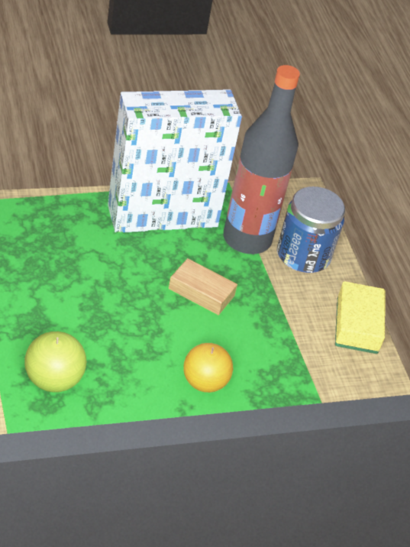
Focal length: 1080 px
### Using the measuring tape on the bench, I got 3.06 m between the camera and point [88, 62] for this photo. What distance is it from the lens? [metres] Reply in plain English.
Seen from the camera, point [88, 62] lies at a depth of 3.06 m.

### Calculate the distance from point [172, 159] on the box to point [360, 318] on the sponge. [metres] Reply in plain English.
The straight-line distance between point [172, 159] on the box and point [360, 318] on the sponge is 0.34 m.

